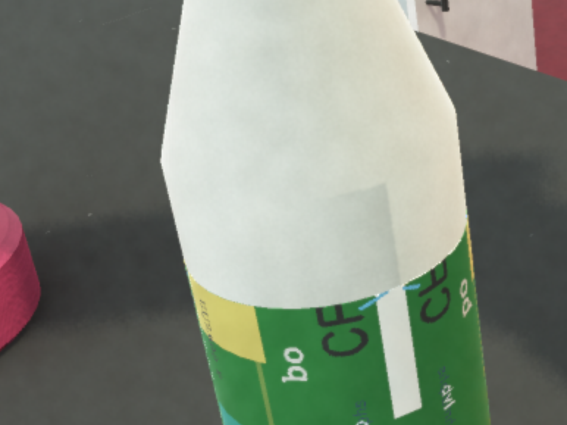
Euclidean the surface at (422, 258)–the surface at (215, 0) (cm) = 6.3
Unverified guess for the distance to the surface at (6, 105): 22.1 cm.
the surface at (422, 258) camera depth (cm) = 24.3
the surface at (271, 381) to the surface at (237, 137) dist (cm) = 5.2
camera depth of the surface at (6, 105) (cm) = 68.3
